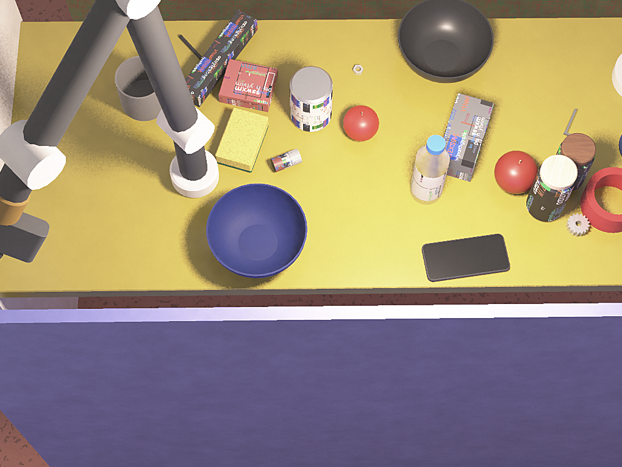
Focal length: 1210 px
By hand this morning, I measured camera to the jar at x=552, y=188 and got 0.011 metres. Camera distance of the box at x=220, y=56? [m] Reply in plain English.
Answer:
Depth: 2.18 metres.
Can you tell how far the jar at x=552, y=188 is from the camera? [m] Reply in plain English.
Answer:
That 0.011 metres doesn't fit this picture. I'd estimate 1.98 metres.
